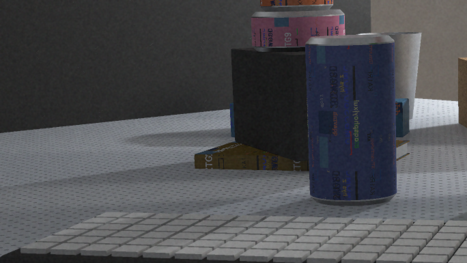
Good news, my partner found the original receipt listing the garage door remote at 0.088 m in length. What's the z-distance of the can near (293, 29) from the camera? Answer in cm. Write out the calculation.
Actual size ≈ 8.3 cm
Opposite edges: (252, 32), (344, 29)
Apparent size = √((344 - 252)² + (32 - 29)²) = 92 px
Focal length ≈ 1170 px
Distance from the camera = focal length × actual size / apparent size = 1170 × 8.3 / 92 = 105.6 cm
